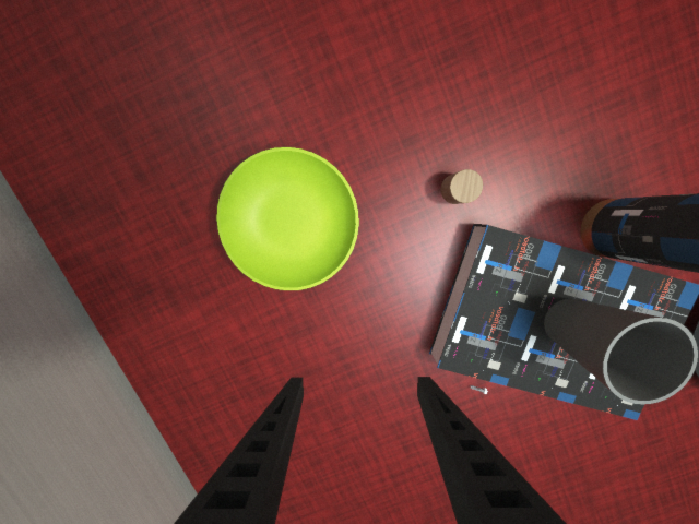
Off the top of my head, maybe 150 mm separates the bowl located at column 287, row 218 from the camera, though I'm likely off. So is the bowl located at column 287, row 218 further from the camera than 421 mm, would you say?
No.
